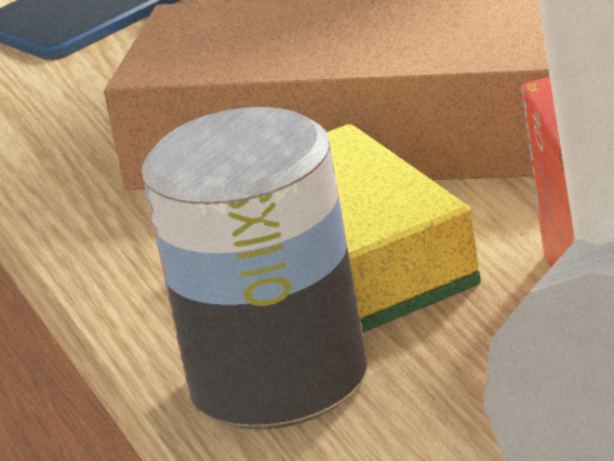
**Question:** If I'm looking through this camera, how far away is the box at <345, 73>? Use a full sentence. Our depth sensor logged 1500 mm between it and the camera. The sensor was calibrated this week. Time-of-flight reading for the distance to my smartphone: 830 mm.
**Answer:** The distance from the camera to the box at <345, 73> is 1500 mm.

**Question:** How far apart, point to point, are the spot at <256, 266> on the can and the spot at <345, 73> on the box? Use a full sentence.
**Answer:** Between the spot at <256, 266> on the can and the spot at <345, 73> on the box, the distance is 256 mm.

